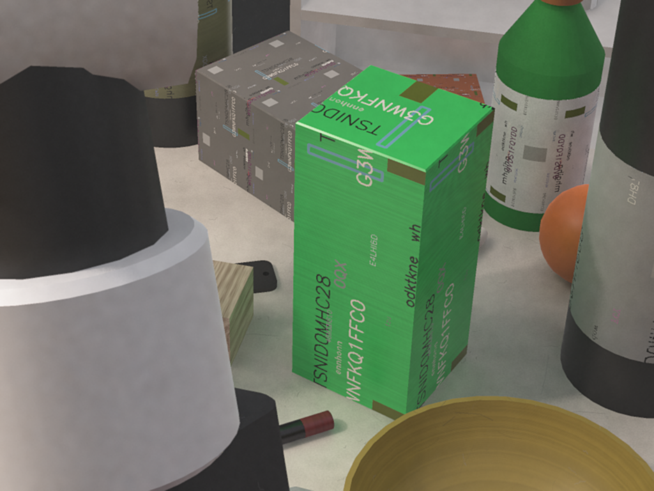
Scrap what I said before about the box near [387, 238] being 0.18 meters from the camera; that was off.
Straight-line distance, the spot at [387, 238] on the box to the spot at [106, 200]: 0.37 meters.
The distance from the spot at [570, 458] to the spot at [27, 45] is 0.46 meters.
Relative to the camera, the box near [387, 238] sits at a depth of 0.68 meters.
